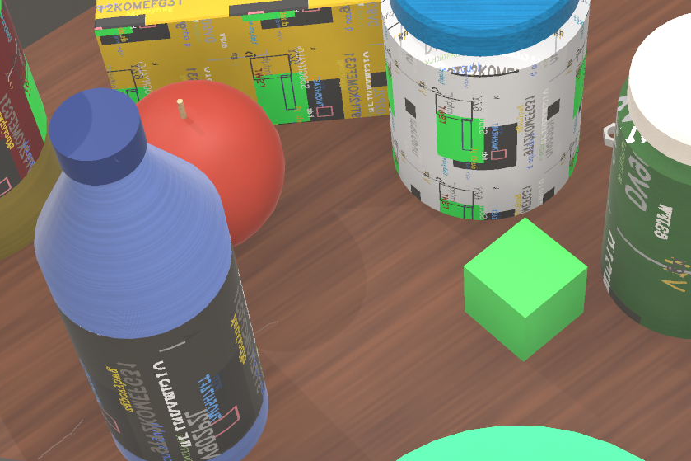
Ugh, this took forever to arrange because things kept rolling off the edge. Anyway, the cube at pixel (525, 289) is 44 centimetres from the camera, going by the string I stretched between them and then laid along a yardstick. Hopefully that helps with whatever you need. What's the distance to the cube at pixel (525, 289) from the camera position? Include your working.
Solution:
Distance from the camera = 44.0 cm (from the question)
Answer: 44.0 cm
